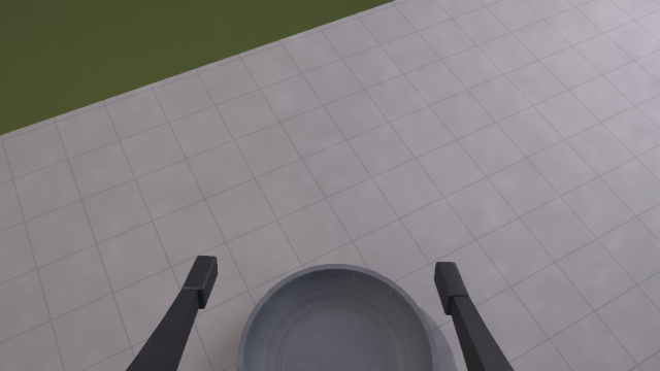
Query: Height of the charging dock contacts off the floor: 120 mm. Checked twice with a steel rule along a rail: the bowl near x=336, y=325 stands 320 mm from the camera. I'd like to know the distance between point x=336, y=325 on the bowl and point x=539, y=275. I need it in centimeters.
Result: 14 centimeters
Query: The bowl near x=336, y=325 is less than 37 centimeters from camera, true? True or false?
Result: true
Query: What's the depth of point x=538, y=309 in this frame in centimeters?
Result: 33.4 centimeters
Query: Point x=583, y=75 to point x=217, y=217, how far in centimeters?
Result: 32.5 centimeters
